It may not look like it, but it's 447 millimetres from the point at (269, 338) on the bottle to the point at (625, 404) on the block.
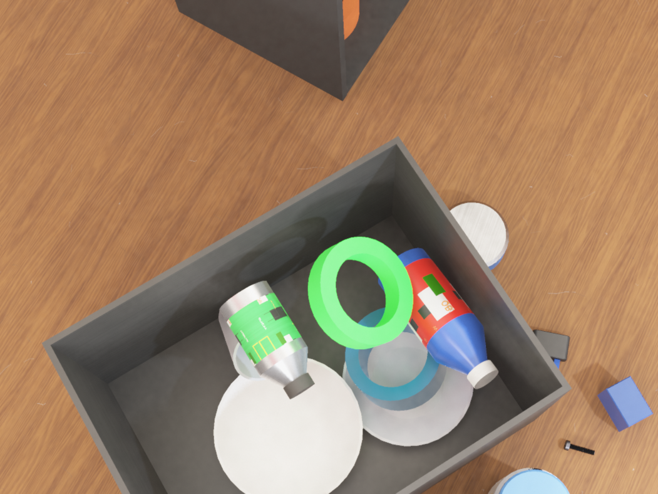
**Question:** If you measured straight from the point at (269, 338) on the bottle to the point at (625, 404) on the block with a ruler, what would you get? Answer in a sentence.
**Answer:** The Euclidean distance from the point at (269, 338) on the bottle to the point at (625, 404) on the block measures 447 millimetres.

